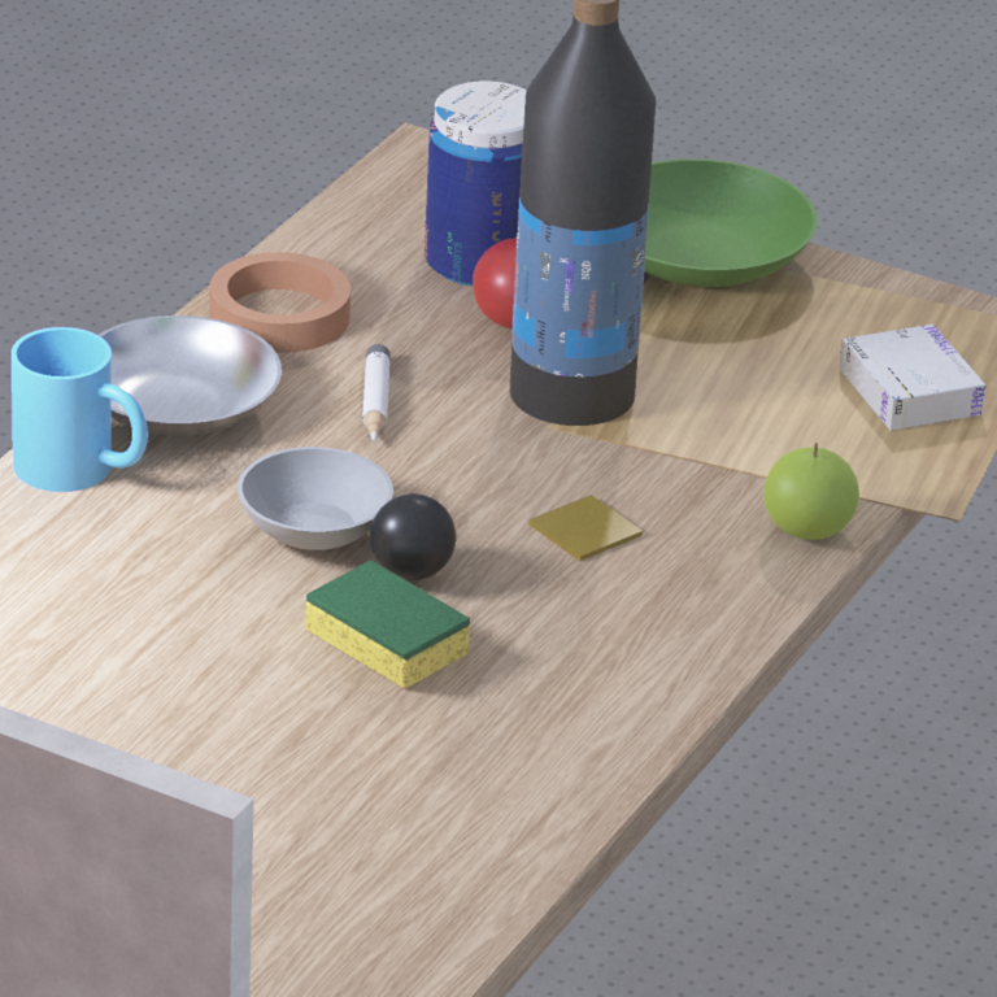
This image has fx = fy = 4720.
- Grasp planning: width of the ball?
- 0.06 metres
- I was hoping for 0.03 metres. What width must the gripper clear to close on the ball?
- 0.06 metres
